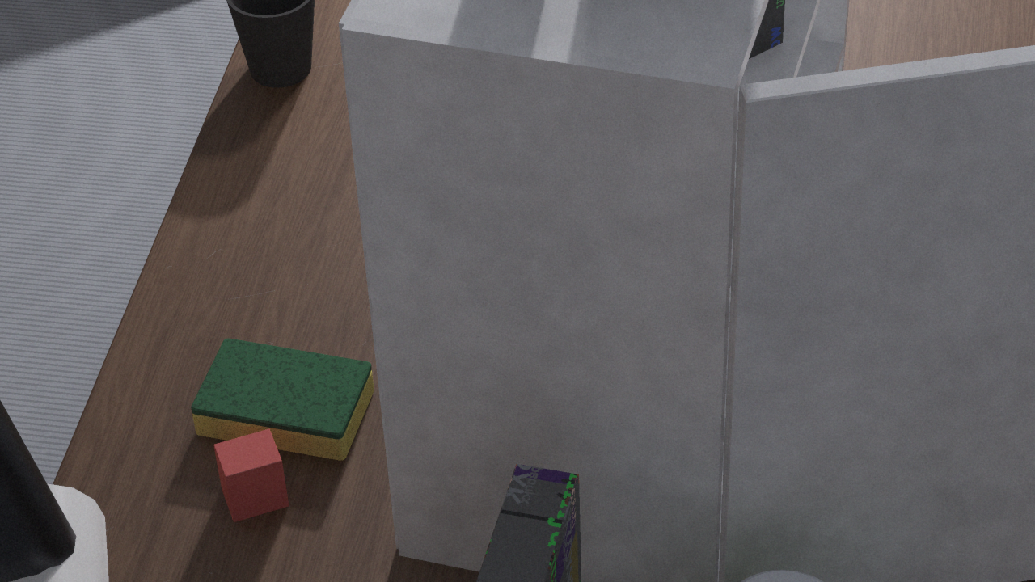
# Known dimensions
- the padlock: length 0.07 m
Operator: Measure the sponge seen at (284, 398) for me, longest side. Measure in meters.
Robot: 0.11
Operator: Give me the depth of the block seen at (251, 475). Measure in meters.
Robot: 1.47
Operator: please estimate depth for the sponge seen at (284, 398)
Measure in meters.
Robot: 1.54
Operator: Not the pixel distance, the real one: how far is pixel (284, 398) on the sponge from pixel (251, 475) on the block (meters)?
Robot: 0.08
